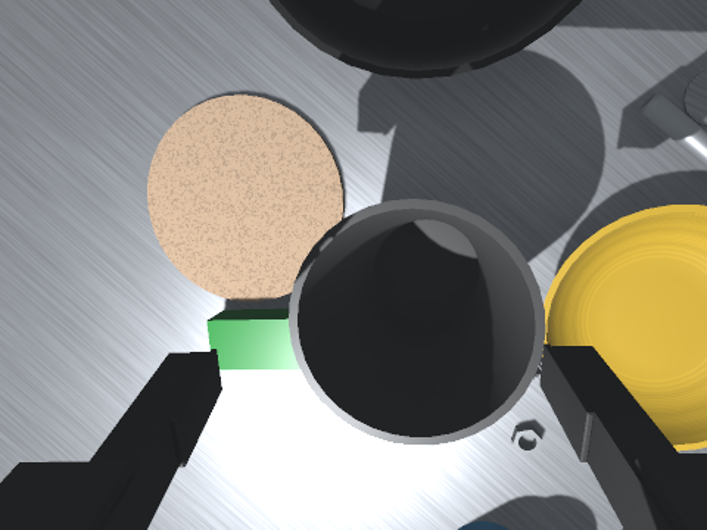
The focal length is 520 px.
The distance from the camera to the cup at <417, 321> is 25.8 cm.
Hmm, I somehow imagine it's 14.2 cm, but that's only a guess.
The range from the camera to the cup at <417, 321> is 25.8 cm.
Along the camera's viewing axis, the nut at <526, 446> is 26 cm out.
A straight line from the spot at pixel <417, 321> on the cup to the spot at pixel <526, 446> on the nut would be 8.5 cm long.
